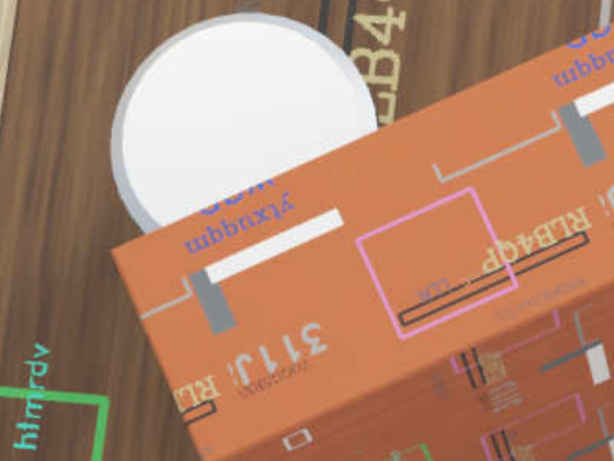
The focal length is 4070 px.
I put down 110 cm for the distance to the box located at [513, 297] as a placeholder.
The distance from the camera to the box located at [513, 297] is 98 cm.
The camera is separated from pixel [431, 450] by 105 cm.
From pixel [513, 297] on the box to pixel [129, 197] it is 17 cm.
